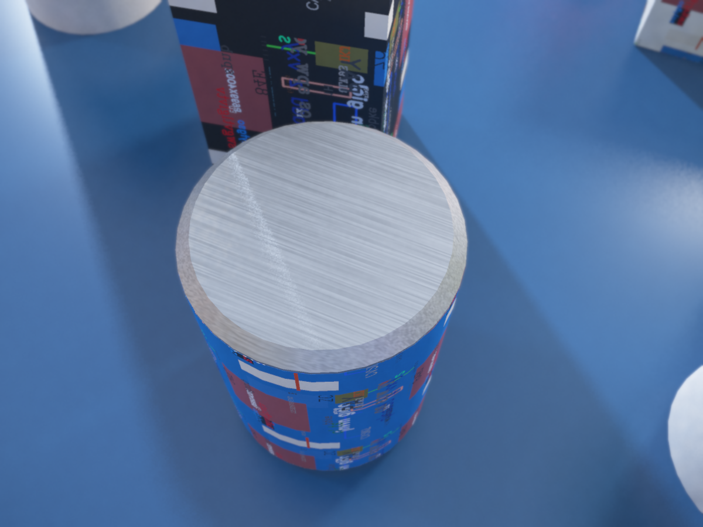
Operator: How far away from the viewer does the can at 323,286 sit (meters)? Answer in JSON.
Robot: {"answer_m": 0.169}
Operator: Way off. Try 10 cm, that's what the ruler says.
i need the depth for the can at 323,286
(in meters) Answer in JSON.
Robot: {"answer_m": 0.1}
